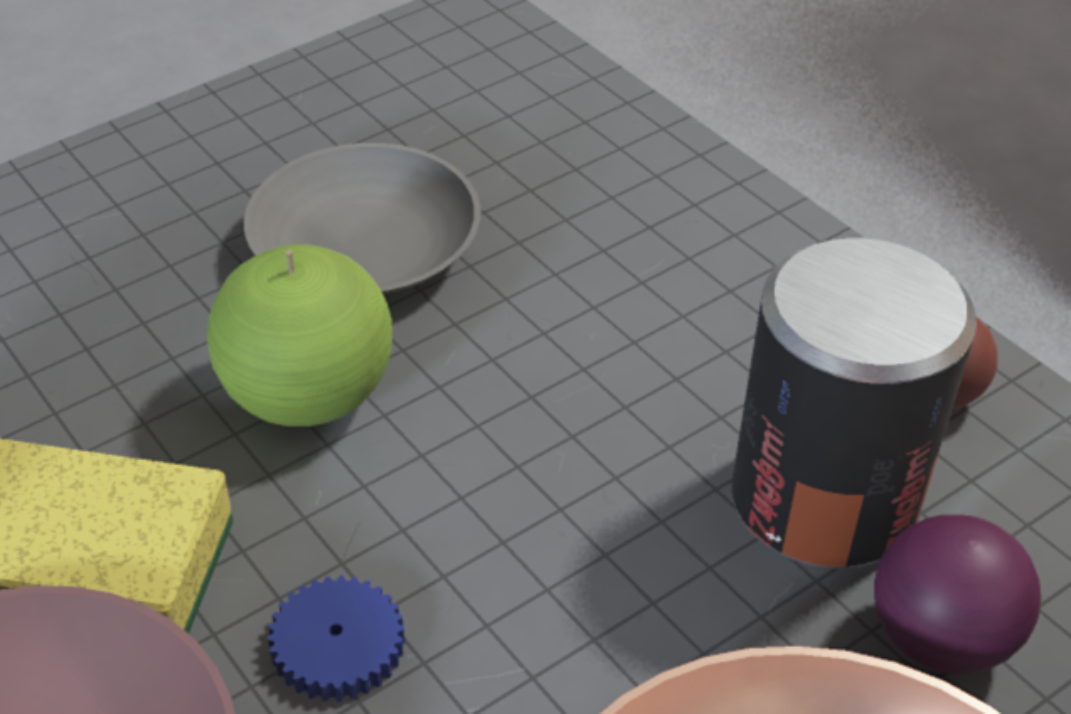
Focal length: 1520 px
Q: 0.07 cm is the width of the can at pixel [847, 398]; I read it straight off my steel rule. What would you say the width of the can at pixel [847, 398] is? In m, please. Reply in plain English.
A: That 0.07 cm doesn't fit this picture. I'd estimate 0.07m.
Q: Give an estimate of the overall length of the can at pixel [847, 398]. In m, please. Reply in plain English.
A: I'd say 0.124m.
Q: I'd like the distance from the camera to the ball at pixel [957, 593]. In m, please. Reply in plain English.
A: Roughly 0.516m.
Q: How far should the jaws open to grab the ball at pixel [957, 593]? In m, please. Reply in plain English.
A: My estimate is 0.055m.
